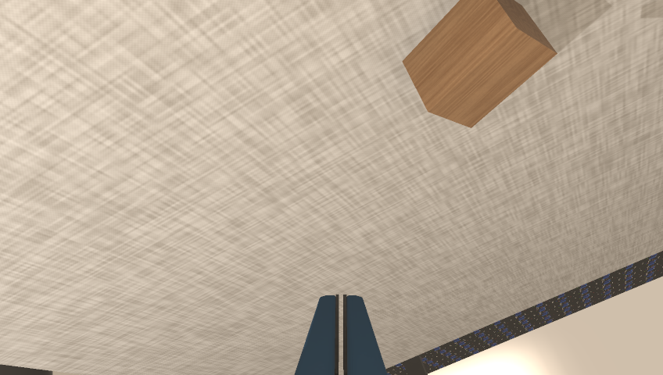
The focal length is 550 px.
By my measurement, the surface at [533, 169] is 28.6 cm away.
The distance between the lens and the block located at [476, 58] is 16.6 cm.
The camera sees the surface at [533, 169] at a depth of 28.6 cm.
